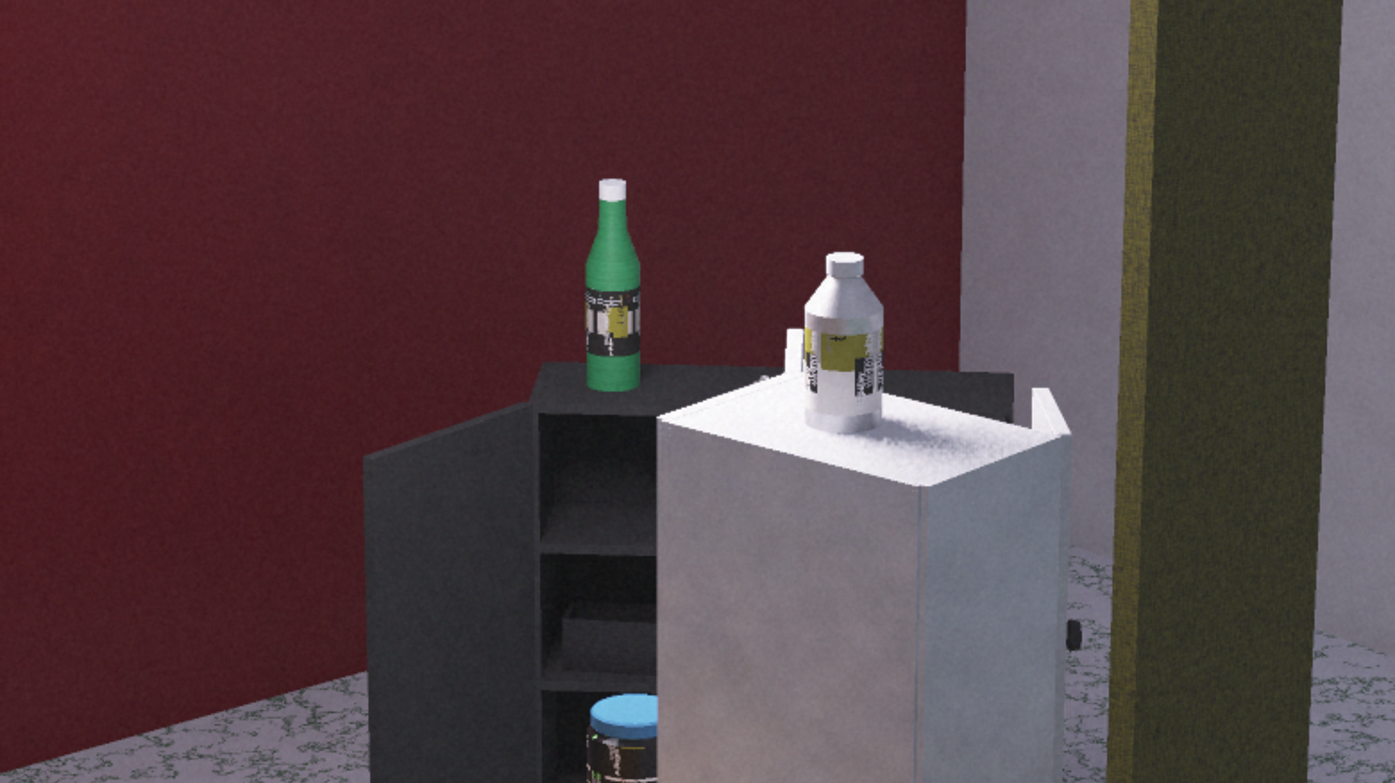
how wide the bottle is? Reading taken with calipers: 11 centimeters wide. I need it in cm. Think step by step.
Real span = 11.0 cm (your figure)
So the width is 11.0 cm.
